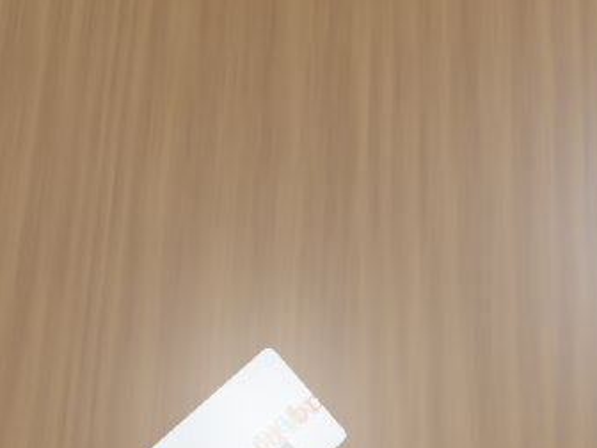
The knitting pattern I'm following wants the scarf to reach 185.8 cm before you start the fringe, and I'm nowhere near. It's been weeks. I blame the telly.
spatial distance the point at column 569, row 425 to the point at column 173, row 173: 21.6 cm
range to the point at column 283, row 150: 40.4 cm
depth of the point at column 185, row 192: 39.8 cm
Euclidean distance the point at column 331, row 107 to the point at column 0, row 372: 20.8 cm
